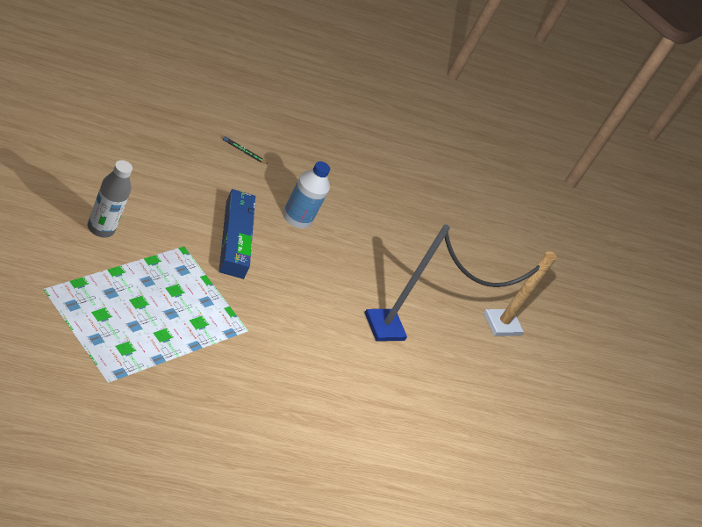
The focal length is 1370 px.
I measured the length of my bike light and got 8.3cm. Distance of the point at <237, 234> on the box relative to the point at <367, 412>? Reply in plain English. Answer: Around 41cm, point to point.
